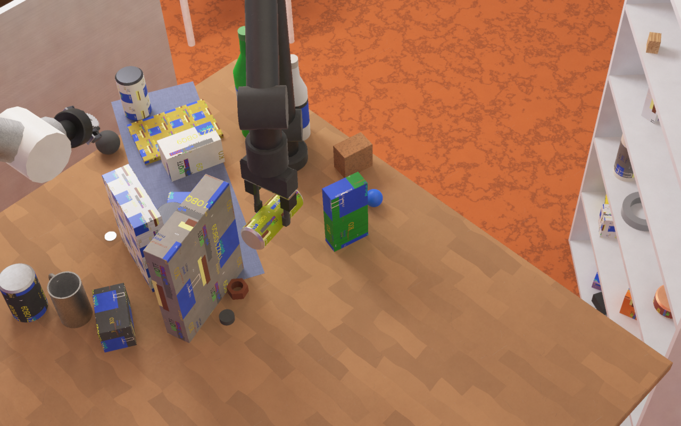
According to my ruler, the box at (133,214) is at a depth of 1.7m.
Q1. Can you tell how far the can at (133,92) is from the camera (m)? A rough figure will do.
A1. Approx. 2m.

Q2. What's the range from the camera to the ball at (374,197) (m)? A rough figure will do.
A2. Approx. 1.9m.

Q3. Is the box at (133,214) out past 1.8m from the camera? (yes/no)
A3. No.

